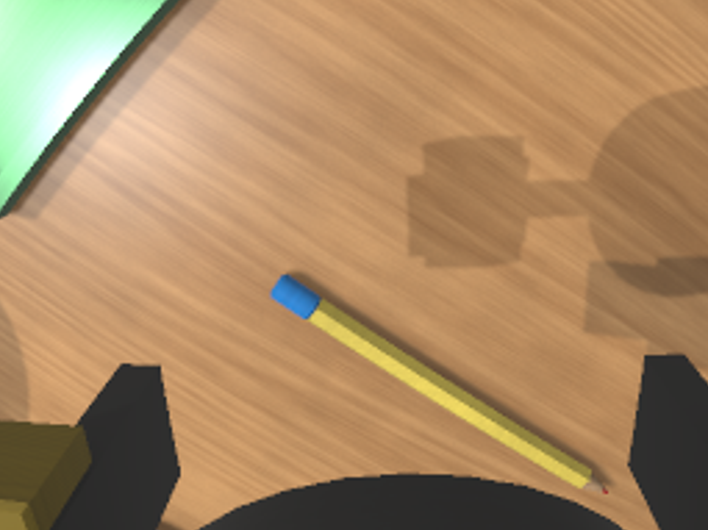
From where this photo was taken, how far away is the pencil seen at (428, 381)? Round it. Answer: The depth of the pencil seen at (428, 381) is 0.22 meters.
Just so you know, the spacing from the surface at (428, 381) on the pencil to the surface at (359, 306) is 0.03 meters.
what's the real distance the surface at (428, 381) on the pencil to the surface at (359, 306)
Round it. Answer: The distance from the surface at (428, 381) on the pencil to the surface at (359, 306) is 0.03 meters.
